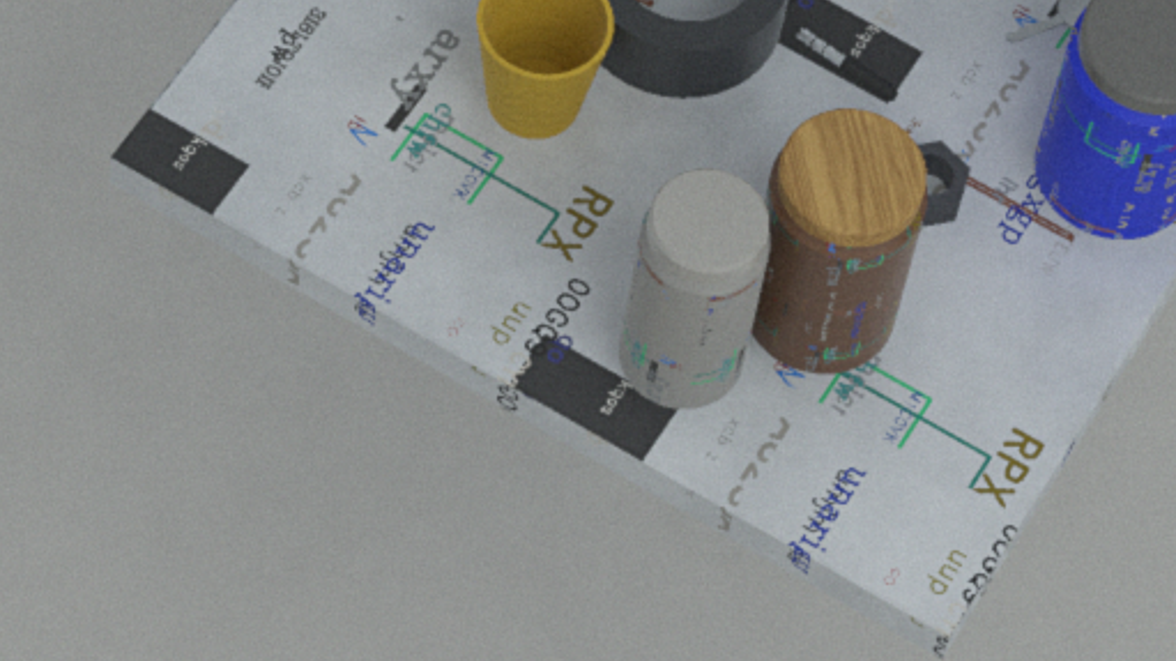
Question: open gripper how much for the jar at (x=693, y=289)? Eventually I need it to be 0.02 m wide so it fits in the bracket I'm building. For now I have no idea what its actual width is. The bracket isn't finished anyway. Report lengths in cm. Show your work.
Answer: Depth: about 260.4 cm
Opposite edges: (633, 276), (755, 300)
Size in pixels = sqrt((755 - 633)^2 + (300 - 276)^2) = 124 px
Focal length: about 5260 px
True size = depth * size in pixels / focal length = 260.4 * 124 / 5260 = 6.1 cm
